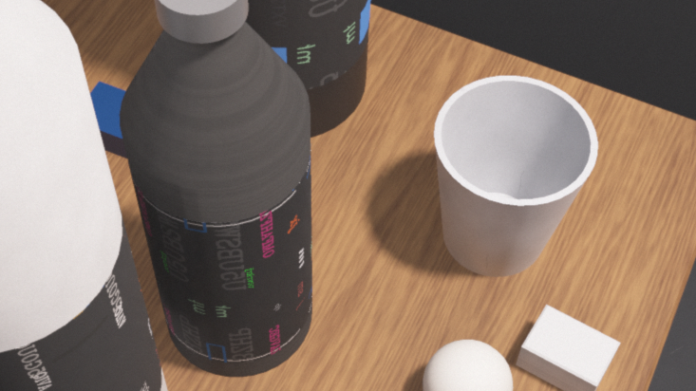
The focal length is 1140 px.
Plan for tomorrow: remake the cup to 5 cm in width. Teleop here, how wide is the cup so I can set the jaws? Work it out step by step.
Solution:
Distance from the camera ≈ 50.6 cm
Edges: (435, 131), (565, 211)
Apparent size = sqrt((565 - 435)^2 + (211 - 131)^2) = 153 px
Actual size = distance from the camera * apparent size / focal length = 50.6 * 153 / 1140 = 6.8 cm
